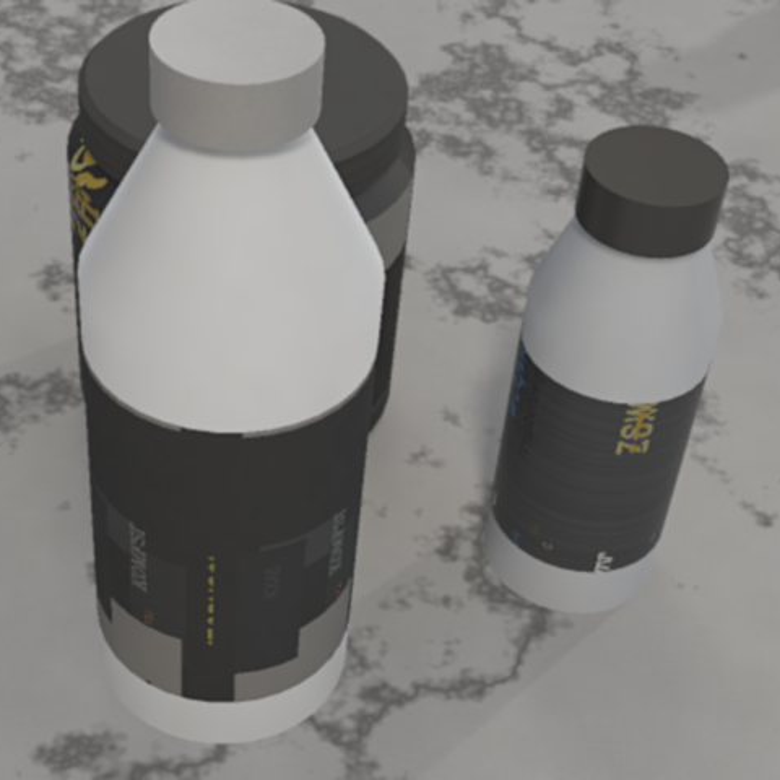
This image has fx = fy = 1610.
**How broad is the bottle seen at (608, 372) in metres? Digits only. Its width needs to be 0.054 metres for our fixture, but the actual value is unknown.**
0.041

